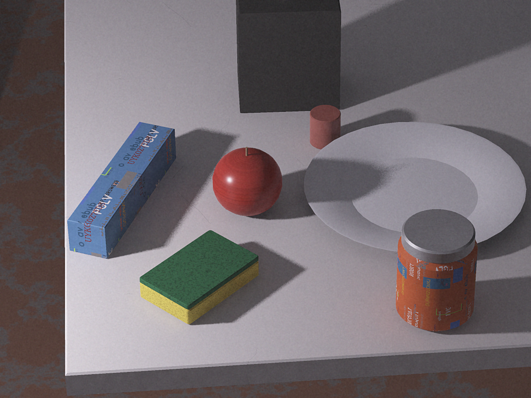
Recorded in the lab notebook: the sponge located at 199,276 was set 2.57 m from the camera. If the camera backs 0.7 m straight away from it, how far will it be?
3.27 m.

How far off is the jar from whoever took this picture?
Roughly 2.46 m.

